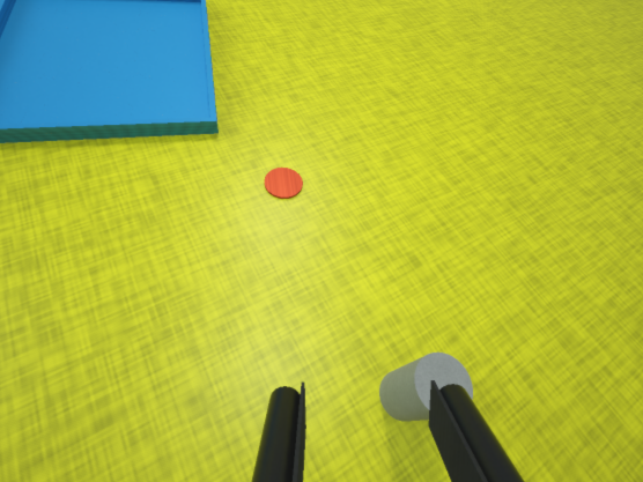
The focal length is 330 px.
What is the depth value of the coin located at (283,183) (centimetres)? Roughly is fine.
22
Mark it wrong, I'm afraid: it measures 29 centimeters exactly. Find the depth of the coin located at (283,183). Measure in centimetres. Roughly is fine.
29
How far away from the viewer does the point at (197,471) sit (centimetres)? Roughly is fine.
19
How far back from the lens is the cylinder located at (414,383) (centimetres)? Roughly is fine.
17
